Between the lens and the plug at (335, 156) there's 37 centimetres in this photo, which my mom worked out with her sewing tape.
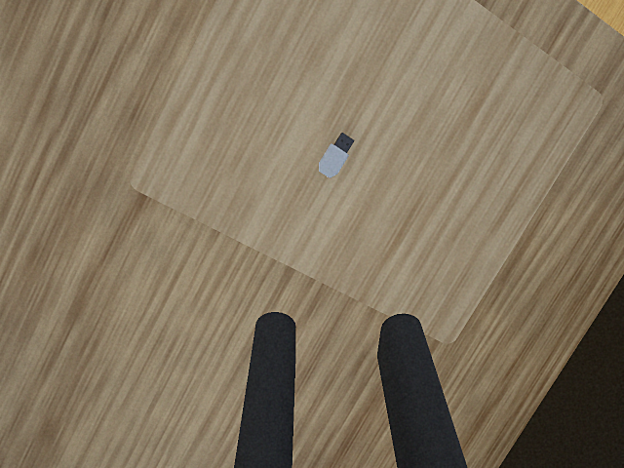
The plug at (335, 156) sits 37 centimetres from the camera.
